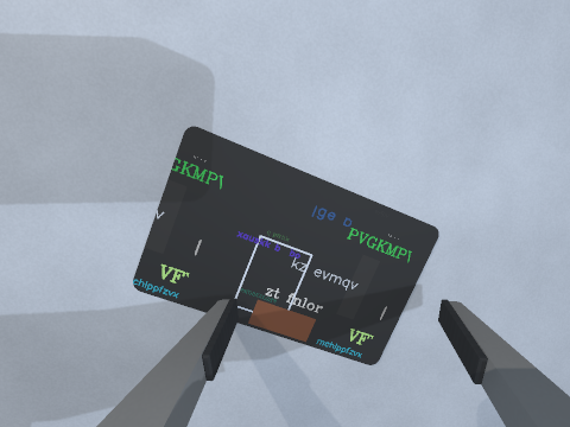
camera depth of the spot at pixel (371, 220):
8.7 cm
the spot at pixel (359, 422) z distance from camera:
10.1 cm
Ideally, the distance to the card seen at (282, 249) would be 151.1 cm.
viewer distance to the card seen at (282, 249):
9 cm
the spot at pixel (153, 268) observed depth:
9.2 cm
